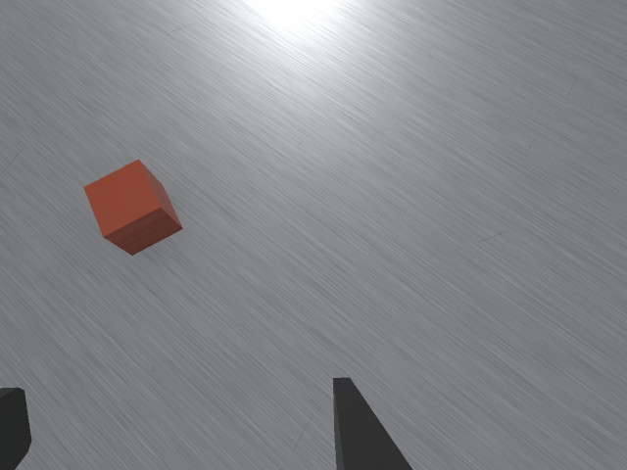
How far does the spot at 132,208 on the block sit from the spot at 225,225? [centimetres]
4.3cm
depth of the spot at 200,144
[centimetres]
24.4cm
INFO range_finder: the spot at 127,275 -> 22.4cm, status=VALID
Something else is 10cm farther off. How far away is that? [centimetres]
32.4cm
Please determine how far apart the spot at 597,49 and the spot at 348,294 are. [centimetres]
17.9cm
